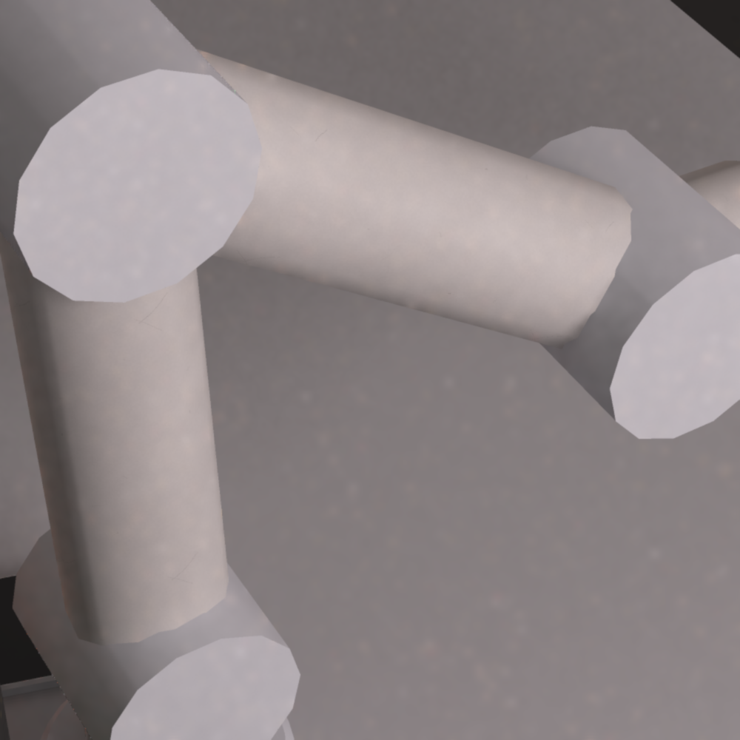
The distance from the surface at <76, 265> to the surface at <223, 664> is 228 mm.
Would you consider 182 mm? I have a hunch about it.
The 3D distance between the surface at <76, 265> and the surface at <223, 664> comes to 228 mm.
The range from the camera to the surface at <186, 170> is 697 mm.
